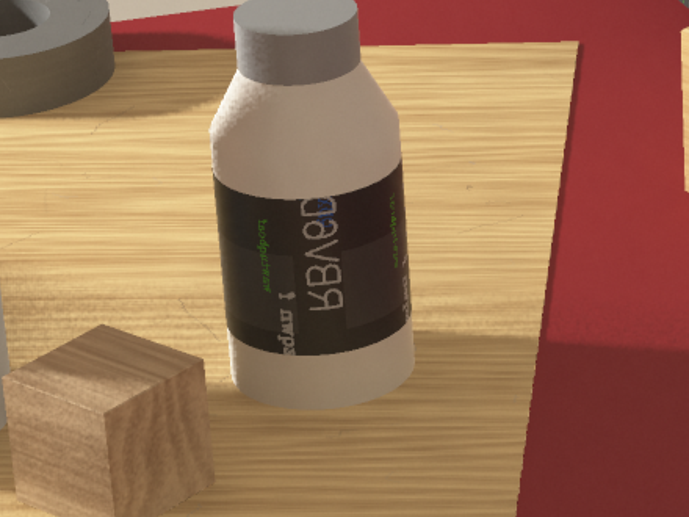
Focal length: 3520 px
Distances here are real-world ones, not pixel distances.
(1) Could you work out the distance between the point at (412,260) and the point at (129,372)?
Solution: 142mm
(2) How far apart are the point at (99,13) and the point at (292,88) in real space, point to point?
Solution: 240mm
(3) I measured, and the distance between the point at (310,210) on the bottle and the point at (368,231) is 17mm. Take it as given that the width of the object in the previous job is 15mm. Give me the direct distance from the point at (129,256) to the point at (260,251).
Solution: 113mm
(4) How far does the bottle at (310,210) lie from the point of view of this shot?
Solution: 862mm
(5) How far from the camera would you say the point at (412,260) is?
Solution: 961mm
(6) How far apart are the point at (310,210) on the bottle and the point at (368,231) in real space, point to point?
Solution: 17mm
